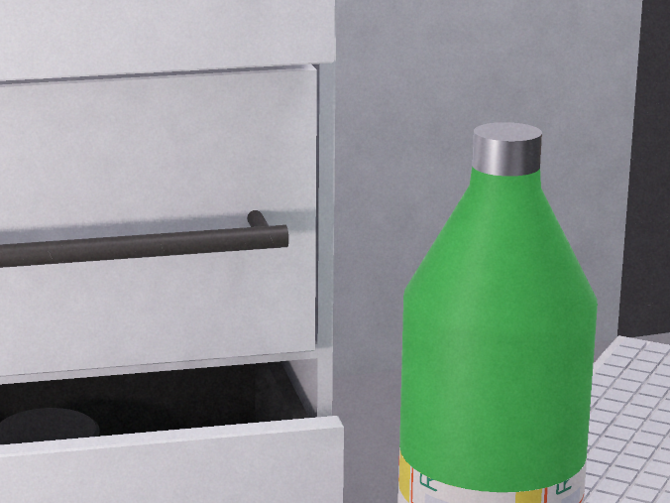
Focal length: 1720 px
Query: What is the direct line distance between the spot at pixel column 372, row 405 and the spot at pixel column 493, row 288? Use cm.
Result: 48.3
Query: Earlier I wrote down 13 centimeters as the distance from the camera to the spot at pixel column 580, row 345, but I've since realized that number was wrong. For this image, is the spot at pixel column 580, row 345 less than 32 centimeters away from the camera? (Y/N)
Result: N.
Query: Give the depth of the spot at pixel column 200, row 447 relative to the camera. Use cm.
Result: 82.1
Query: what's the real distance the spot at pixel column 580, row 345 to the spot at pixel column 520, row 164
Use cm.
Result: 8.6
